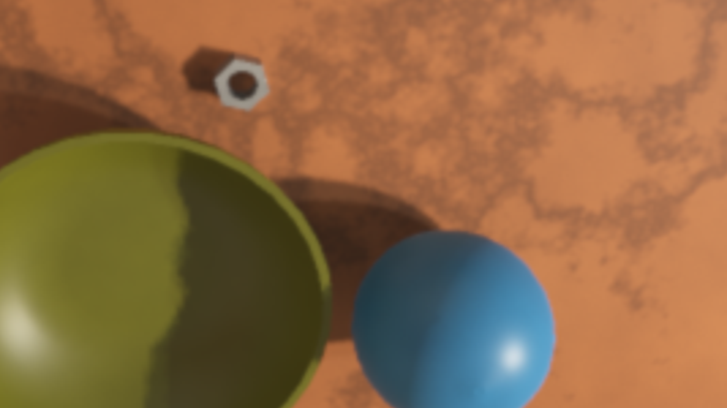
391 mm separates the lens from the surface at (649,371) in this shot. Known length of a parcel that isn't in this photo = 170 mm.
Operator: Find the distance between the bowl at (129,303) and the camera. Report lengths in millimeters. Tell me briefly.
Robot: Depth: 332 mm.
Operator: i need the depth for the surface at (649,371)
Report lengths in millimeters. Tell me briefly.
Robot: 391 mm.
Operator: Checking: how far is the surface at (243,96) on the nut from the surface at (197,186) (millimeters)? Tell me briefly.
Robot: It comes to 36 mm.
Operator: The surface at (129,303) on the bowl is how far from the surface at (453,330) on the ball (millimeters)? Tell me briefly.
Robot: It comes to 119 mm.
